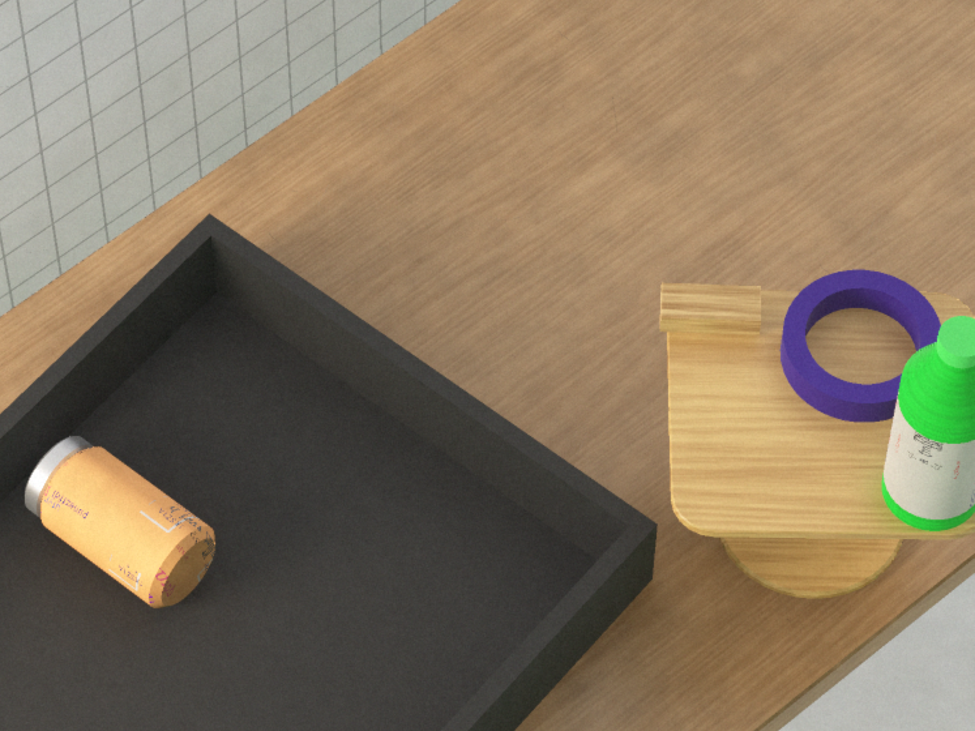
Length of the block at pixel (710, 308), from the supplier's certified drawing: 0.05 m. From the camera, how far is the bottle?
approximately 1.73 m

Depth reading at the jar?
approximately 1.88 m

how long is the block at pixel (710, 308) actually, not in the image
0.05 m

